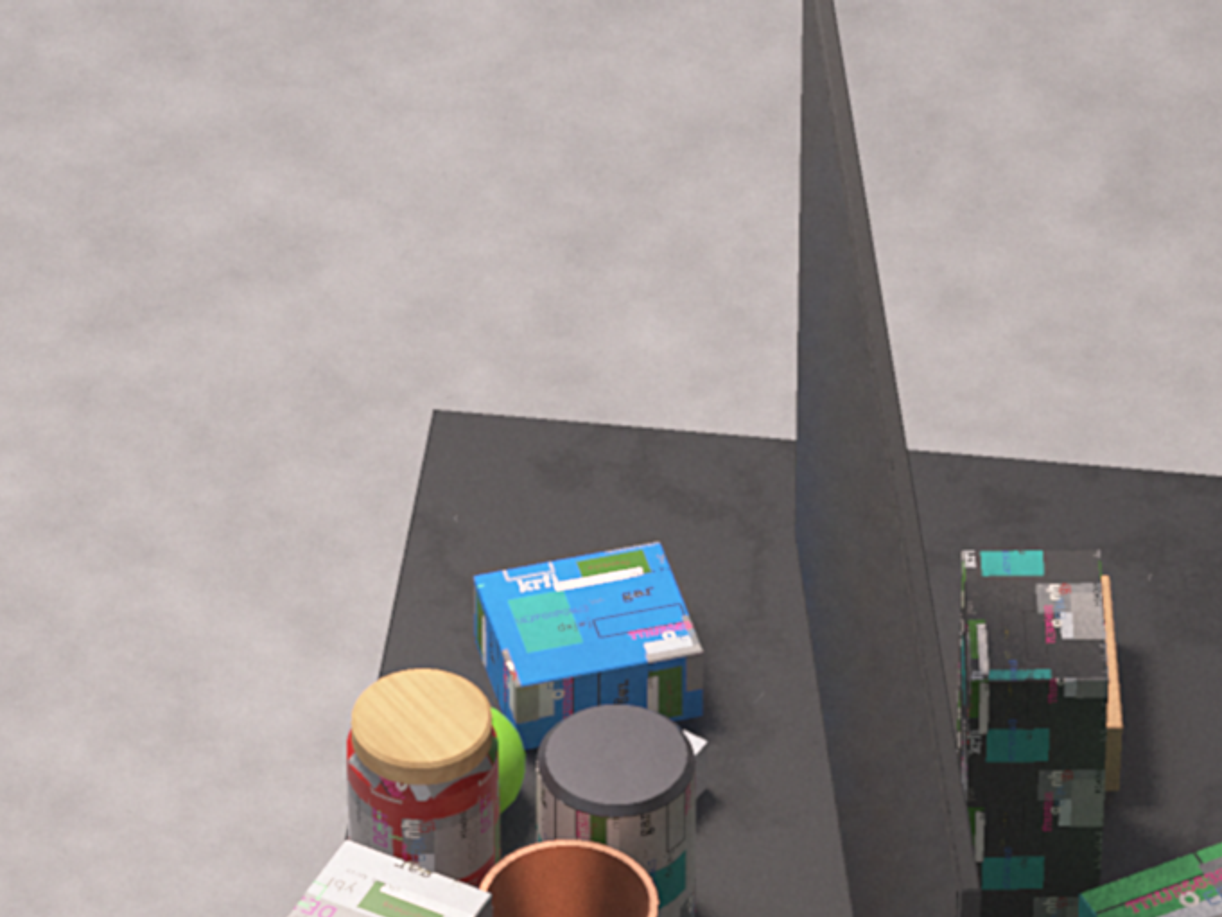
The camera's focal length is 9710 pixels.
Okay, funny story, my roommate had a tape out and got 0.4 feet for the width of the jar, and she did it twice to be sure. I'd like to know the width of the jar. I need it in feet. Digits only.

0.4

